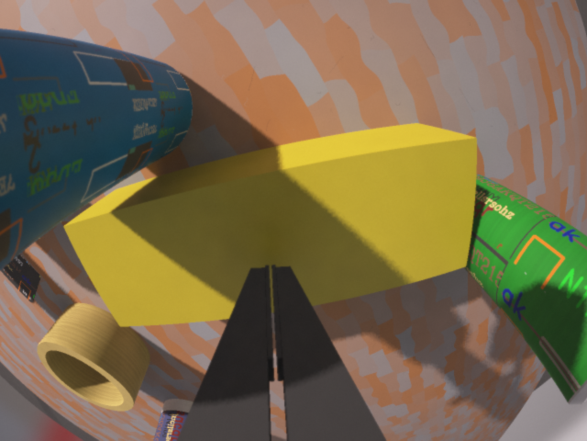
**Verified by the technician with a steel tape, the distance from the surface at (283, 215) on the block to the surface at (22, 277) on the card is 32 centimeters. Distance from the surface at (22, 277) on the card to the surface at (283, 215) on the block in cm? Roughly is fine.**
32 centimeters

